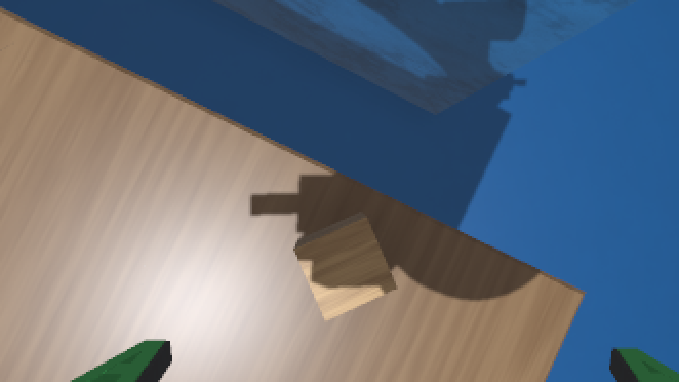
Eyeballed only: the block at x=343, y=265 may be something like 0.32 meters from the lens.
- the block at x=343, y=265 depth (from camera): 0.21 meters.
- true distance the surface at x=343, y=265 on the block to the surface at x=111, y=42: 1.01 meters.
